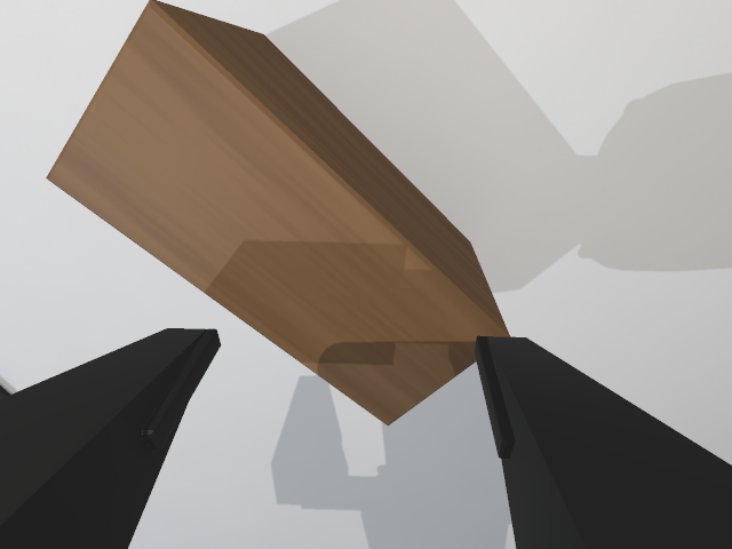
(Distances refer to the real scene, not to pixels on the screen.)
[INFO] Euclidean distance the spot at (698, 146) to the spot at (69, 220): 207 millimetres
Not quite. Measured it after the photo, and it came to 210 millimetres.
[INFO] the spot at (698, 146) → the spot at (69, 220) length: 210 millimetres
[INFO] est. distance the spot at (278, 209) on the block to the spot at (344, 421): 130 millimetres
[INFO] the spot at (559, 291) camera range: 143 millimetres
